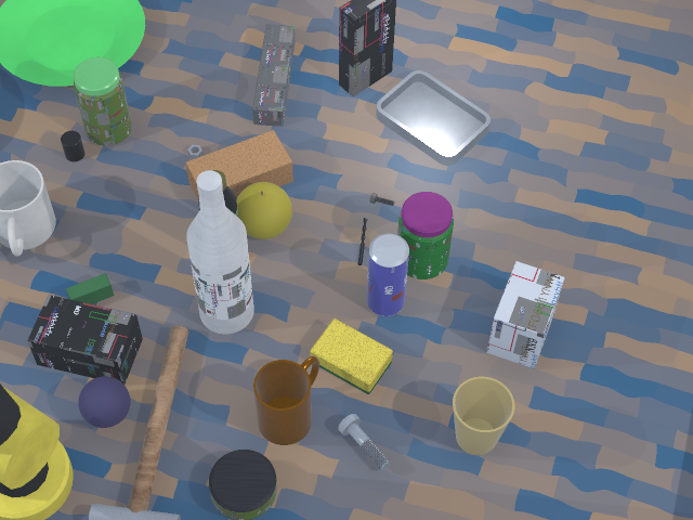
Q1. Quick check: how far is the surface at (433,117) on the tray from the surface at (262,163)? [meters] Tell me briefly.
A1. Estimated: 0.29m.

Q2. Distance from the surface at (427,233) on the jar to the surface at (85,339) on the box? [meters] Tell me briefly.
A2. Just about 0.47m.

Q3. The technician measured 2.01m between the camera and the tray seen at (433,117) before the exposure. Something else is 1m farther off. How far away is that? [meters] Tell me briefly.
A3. Going by the figure you gave, it's 3.01m.

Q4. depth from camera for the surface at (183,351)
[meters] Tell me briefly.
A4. The camera is 1.76m from the surface at (183,351).

